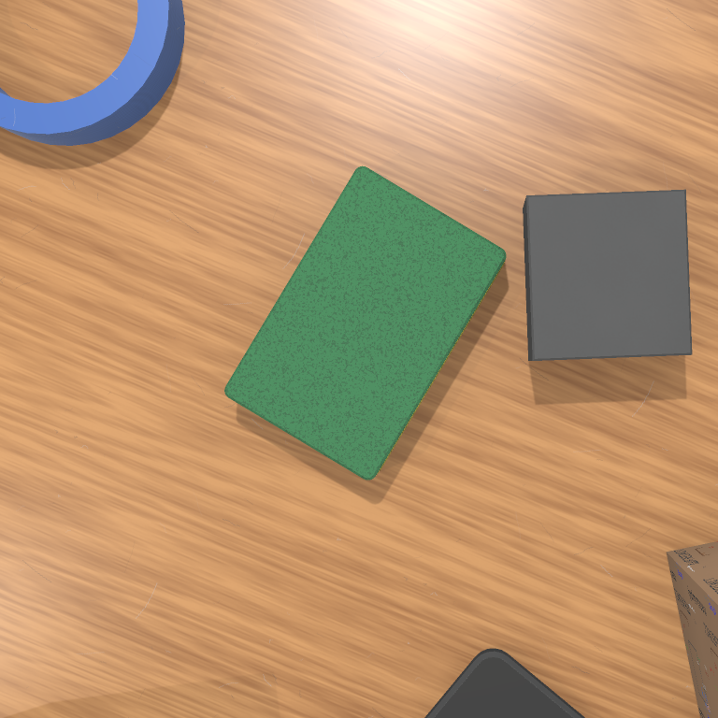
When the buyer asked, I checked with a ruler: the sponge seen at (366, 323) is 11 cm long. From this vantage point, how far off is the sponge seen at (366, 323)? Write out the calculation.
True span = 11.0 cm (as stated)
Edge pixels: (297, 438), (434, 208)
Apparent span = sqrt((434 - 297)**2 + (438 - 208)**2) = 268 px
Focal length ~ 1080 px
Distance from the camera = focal length * true span / apparent span = 1080 * 11.0 / 268 = 44.3 cm
